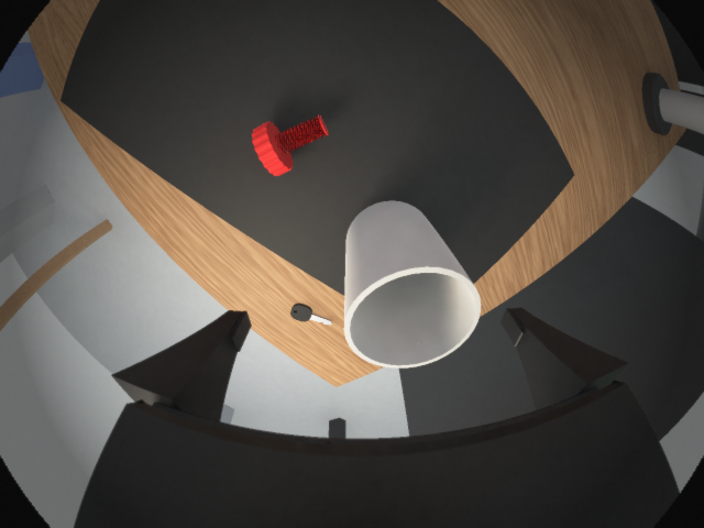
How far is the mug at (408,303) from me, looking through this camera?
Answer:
19.5 centimetres
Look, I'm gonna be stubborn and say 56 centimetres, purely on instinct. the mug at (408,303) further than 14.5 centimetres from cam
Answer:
yes
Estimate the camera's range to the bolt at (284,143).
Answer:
14.5 centimetres
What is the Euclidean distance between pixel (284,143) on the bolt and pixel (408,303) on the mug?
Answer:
15 centimetres
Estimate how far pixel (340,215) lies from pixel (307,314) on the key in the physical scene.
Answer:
11.1 centimetres
